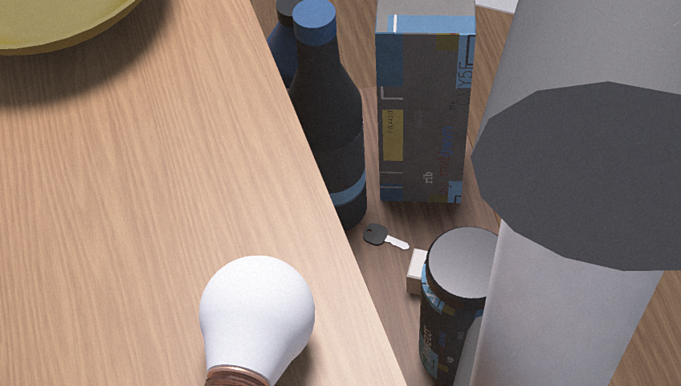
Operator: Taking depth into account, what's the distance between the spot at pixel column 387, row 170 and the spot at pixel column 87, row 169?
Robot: About 369 mm.
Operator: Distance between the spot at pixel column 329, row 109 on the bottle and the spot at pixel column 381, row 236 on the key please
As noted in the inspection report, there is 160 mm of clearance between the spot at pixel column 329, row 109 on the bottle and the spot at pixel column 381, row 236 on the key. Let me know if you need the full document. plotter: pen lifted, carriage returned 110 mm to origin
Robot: 160 mm.
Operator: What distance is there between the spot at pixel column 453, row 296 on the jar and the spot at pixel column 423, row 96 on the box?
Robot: About 177 mm.
